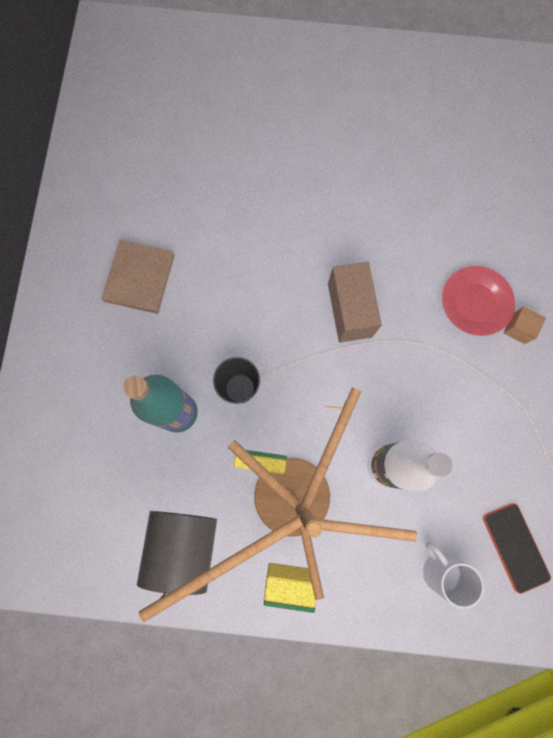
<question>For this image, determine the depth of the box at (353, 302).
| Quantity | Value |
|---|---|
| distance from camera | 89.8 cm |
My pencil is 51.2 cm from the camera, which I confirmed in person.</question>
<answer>89.8 cm</answer>
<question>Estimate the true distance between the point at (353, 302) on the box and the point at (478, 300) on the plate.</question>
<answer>27.6 cm</answer>
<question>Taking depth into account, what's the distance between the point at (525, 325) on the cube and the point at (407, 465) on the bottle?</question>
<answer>42.1 cm</answer>
